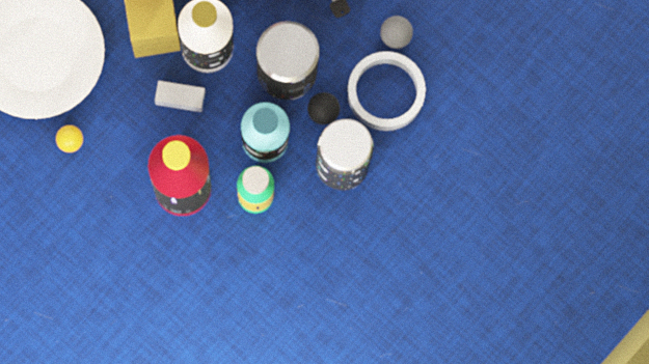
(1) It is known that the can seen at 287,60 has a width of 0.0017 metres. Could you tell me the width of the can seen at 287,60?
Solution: It looks closer to 0.07 metres, so I'd double-check that 0.0017 metres.
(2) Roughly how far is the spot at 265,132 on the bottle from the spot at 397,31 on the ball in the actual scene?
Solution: about 0.23 metres
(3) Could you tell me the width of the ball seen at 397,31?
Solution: about 0.04 metres
